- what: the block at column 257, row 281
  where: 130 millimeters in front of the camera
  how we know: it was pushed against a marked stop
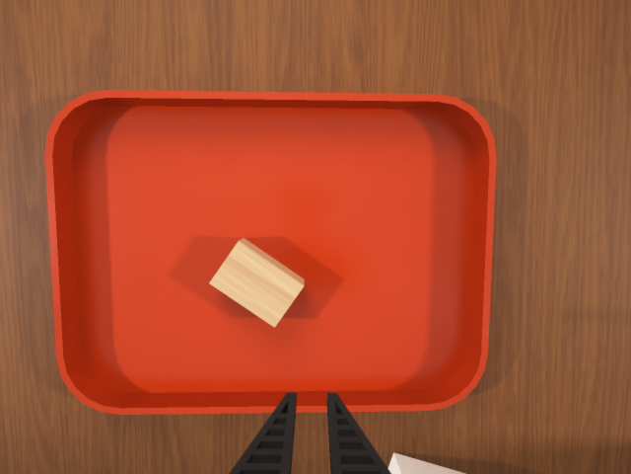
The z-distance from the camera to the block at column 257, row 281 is 130 millimeters.
